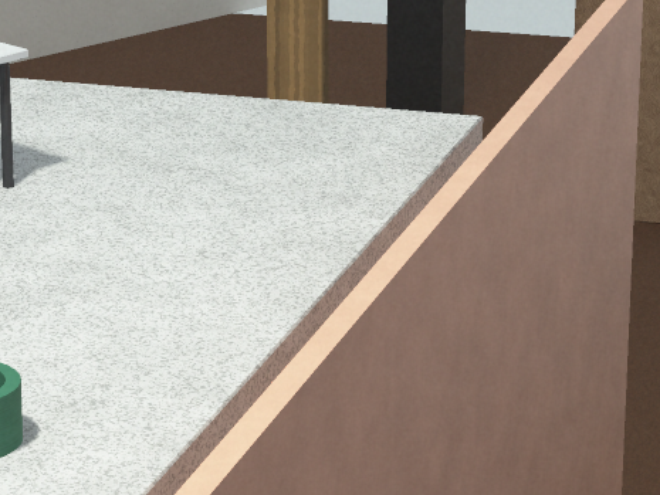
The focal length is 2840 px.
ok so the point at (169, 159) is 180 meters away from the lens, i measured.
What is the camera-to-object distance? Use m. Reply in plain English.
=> I think there's been a mix-up: it looks like 2.82 meters, not 180 meters.
